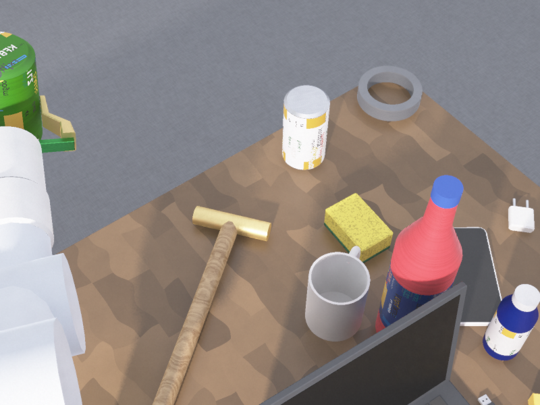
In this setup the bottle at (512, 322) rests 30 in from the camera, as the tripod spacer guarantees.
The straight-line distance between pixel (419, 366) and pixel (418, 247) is 4.8 in.
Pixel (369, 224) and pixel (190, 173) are 33.9 in apart.
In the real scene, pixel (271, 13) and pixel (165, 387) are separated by 56.2 in, point to point.
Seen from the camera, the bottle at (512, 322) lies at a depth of 30 in.
